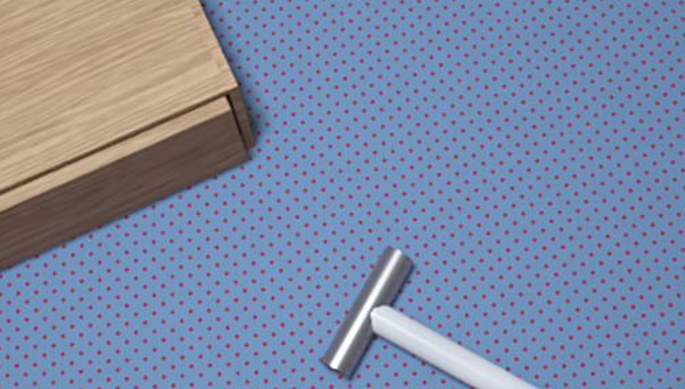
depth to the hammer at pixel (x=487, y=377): 1.202 m.
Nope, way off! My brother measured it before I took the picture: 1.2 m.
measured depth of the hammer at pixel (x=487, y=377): 1.2 m.
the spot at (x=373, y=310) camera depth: 1.218 m.
